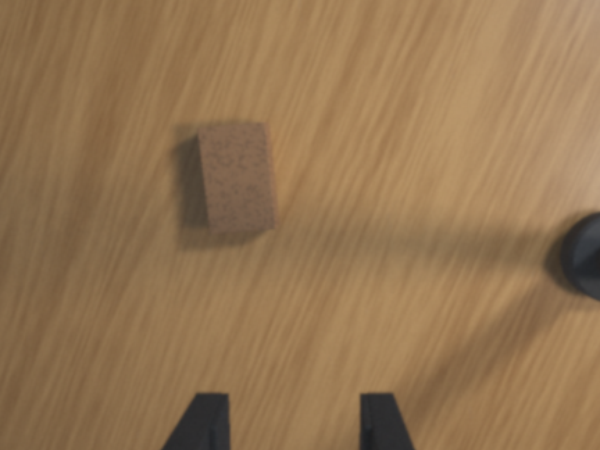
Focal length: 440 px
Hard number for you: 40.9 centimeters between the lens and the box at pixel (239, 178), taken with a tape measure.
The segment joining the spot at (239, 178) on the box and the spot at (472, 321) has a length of 27.8 centimeters.
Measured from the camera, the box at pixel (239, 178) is 40.9 centimeters away.
